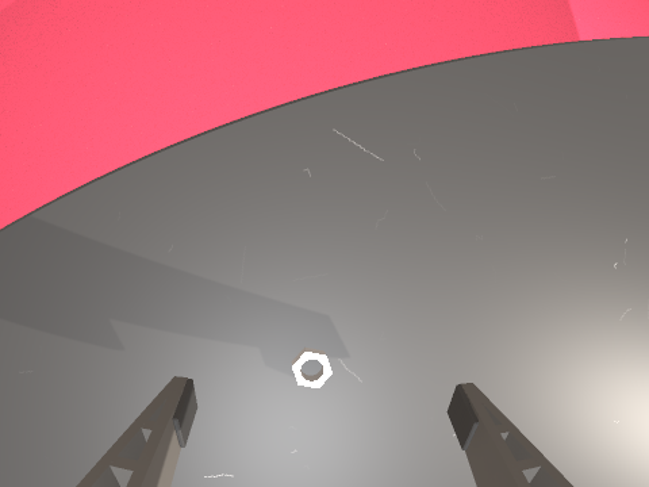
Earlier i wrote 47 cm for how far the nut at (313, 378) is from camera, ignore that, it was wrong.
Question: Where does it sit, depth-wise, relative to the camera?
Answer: 13.2 cm

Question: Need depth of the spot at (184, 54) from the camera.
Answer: 105.1 cm

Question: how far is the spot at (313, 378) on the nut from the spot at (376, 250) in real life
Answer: 5.3 cm

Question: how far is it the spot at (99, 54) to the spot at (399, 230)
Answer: 135.2 cm

